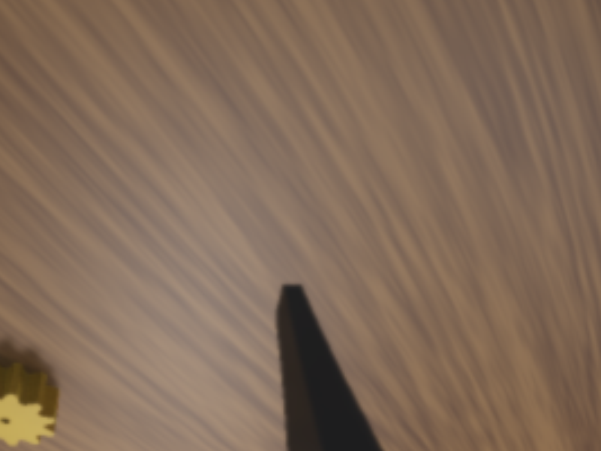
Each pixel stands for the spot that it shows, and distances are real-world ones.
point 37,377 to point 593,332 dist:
28 centimetres
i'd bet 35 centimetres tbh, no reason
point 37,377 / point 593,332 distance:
28 centimetres
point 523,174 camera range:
28 centimetres
